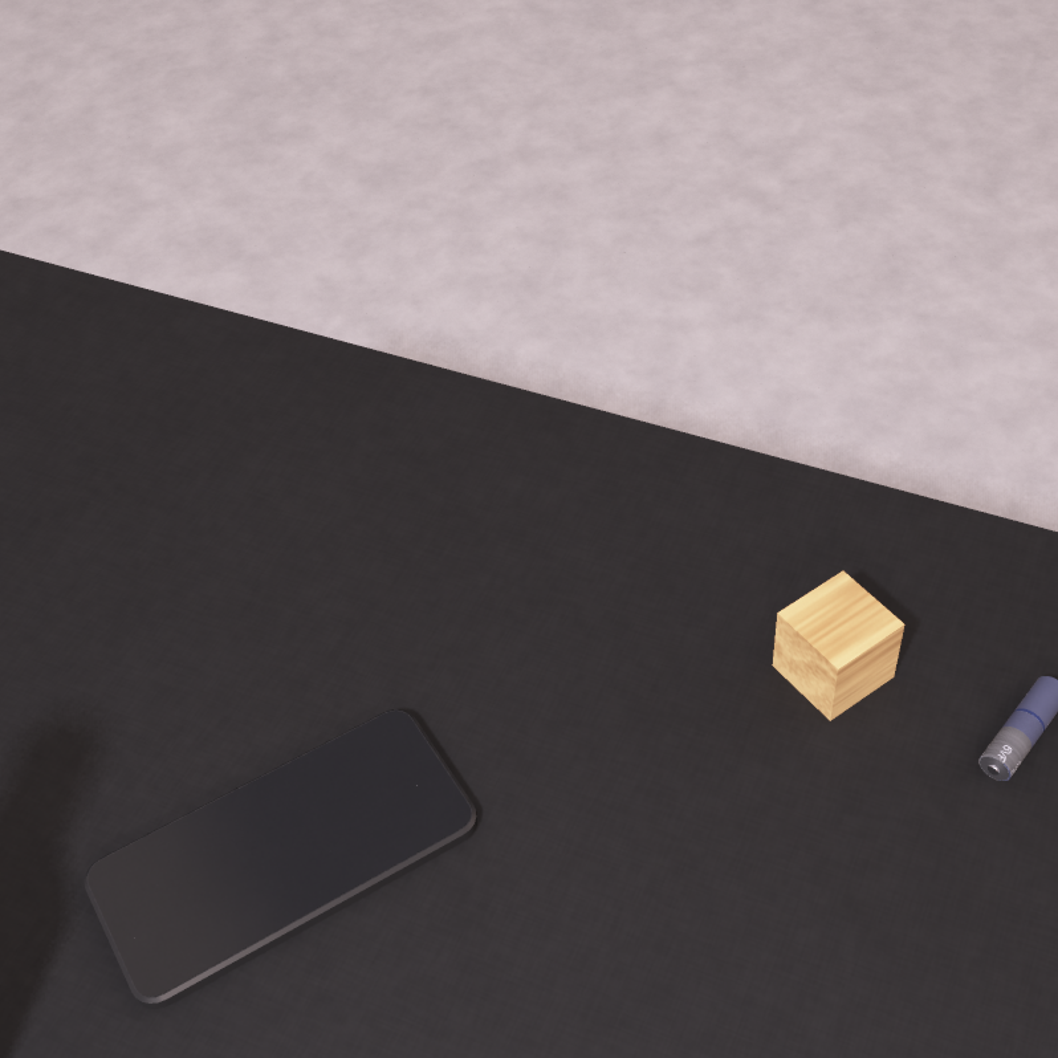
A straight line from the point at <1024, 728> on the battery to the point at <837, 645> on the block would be 83mm long.
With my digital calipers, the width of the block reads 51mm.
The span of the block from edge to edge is 51mm.
